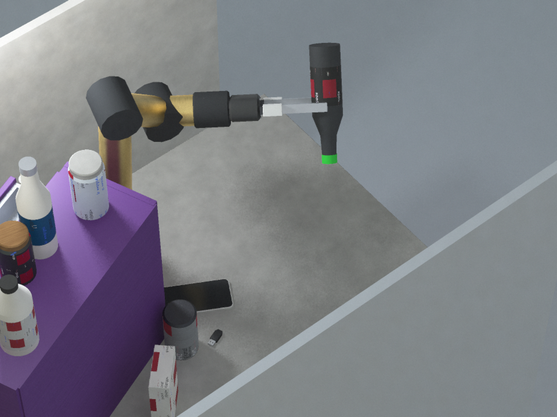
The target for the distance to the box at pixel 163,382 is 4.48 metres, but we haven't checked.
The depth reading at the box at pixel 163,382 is 3.43 metres.
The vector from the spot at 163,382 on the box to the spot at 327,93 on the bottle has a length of 0.64 metres.
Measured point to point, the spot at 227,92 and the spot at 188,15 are 0.47 metres apart.
